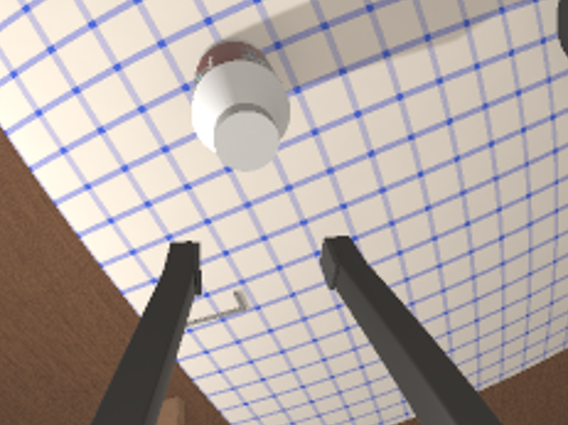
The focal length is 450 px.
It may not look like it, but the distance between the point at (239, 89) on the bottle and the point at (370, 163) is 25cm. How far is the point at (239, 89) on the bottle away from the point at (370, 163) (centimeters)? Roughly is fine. 25cm.
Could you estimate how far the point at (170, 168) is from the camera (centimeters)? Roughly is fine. 48cm.
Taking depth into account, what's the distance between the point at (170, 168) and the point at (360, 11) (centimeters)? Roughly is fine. 26cm.
